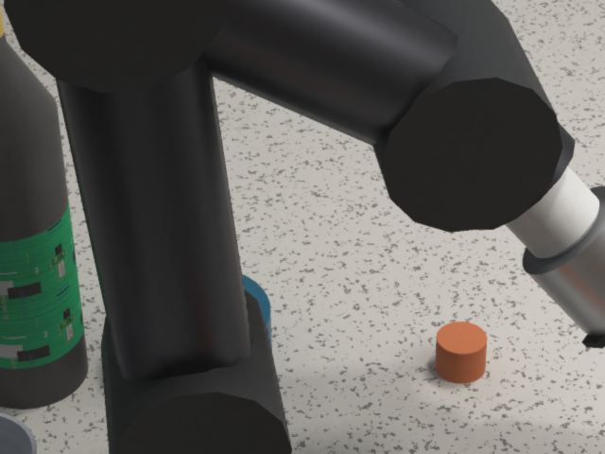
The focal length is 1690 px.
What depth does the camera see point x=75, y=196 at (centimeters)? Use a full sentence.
Point x=75, y=196 sits 148.2 centimetres from the camera.
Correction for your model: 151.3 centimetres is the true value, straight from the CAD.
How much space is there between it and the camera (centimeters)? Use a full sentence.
The z-distance from the camera to point x=75, y=196 is 151.3 centimetres.
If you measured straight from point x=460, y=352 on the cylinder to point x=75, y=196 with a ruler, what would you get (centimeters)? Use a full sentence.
A string stretched from point x=460, y=352 on the cylinder to point x=75, y=196 would measure 41.7 centimetres.
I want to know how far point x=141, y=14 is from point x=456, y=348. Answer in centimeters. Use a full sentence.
The direct distance between point x=141, y=14 and point x=456, y=348 works out to 51.7 centimetres.
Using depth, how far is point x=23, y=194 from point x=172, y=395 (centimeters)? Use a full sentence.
Going straight from point x=23, y=194 to point x=172, y=395 covers 23.9 centimetres.
